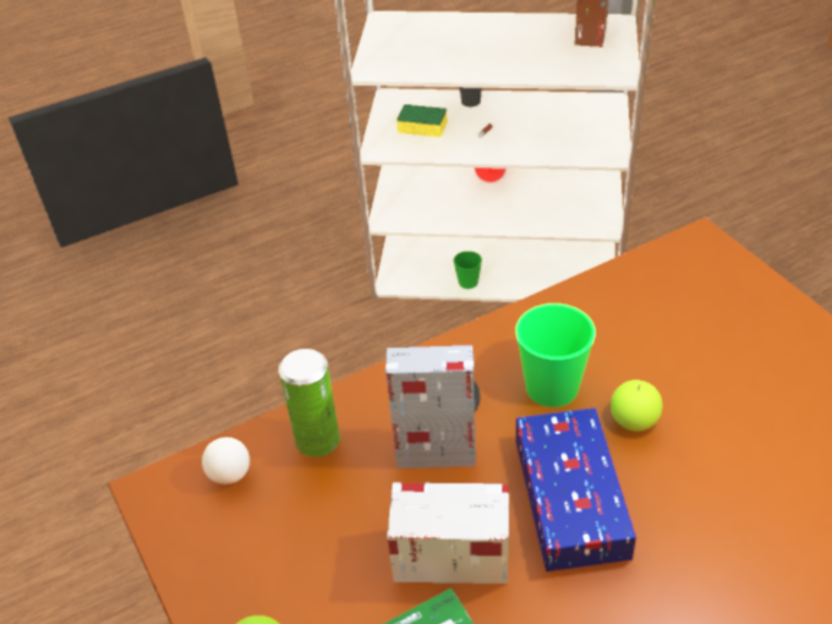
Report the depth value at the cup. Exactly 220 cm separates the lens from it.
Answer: 220 cm from the camera.
